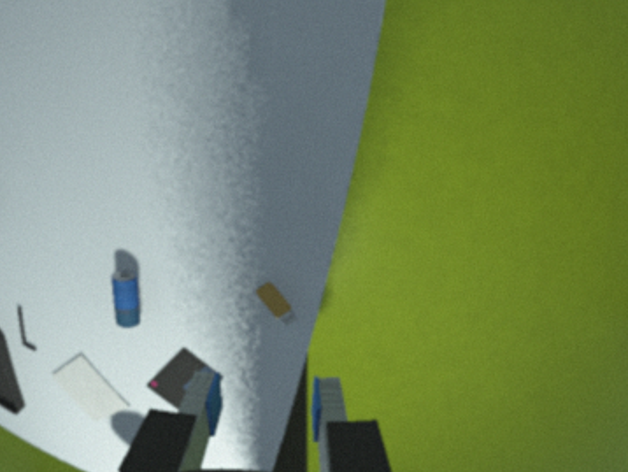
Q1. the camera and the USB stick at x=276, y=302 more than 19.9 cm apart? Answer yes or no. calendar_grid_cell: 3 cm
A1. yes

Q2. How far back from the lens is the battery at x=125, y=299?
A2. 27.2 cm

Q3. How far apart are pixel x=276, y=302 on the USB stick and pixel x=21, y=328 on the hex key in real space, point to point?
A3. 33.9 cm

